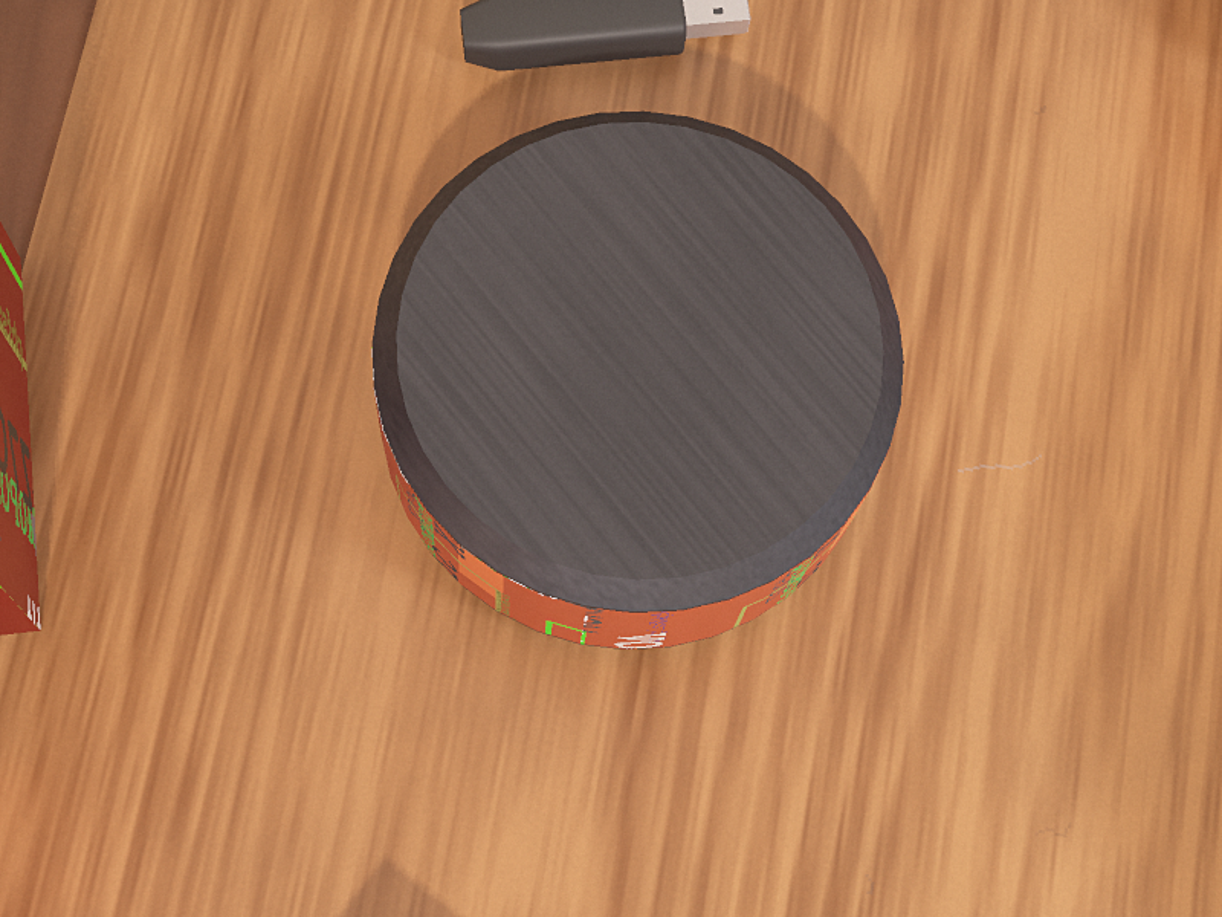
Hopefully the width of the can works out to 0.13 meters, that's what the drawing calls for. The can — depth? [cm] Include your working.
Real size ~ 8.4 cm
Opposite edges: (392, 258), (865, 495)
Apparent size = sqrt((865 - 392)**2 + (495 - 258)**2) = 529 px
Focal length ~ 2110 px
Depth = focal length * real size / apparent size = 2110 * 8.4 / 529 = 33.5 cm
